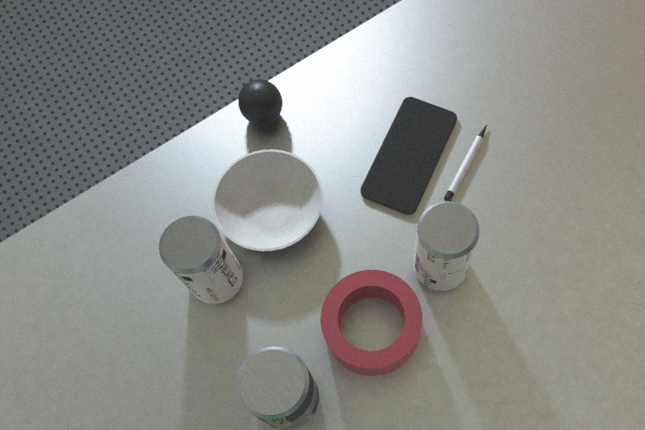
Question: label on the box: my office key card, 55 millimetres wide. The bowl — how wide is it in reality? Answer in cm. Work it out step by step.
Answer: Depth ≈ 83.3 cm
Edges: (212, 200), (322, 200)
Size in pixels = 322 − 212 = 110 px
Focal length ≈ 680 px
True size = depth × size in pixels ÷ focal length = 83.3 × 110 ÷ 680 = 13.5 cm
